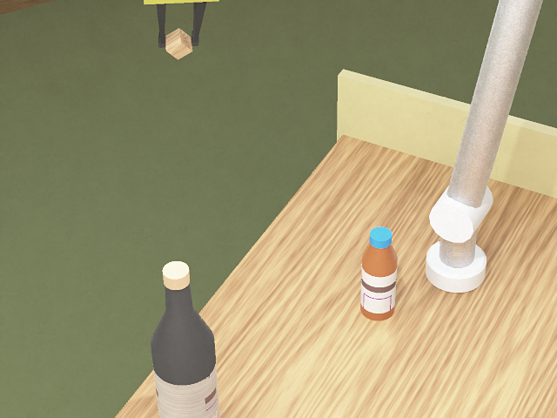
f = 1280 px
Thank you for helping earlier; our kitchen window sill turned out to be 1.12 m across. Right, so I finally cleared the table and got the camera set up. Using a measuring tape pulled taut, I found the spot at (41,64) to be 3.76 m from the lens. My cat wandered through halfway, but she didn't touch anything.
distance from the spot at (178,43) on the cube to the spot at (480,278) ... 0.56 m.
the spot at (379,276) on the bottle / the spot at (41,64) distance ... 2.23 m.
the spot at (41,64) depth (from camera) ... 3.76 m.
